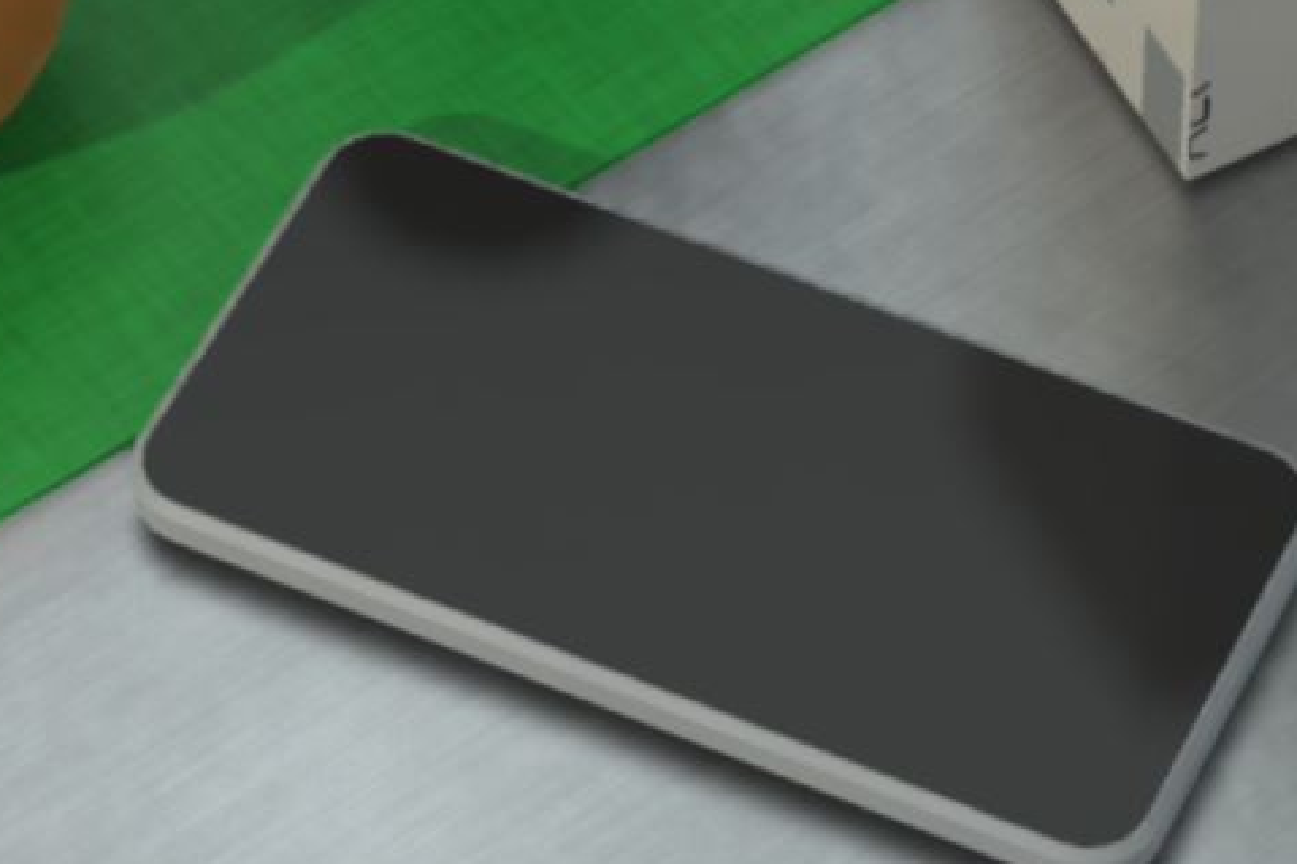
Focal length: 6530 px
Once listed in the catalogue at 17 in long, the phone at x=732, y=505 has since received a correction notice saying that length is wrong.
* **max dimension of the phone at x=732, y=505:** 6 in
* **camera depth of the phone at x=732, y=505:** 35.1 in
